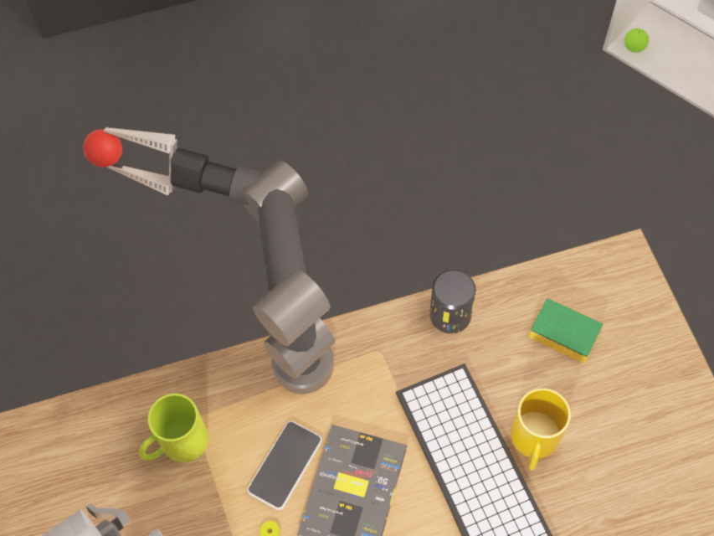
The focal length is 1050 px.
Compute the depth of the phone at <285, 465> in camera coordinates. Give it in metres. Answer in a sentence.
The phone at <285, 465> sits about 1.73 m away.
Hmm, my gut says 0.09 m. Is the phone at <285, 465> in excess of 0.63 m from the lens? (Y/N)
Y
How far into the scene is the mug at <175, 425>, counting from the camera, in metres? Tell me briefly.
Estimated at 1.77 m.
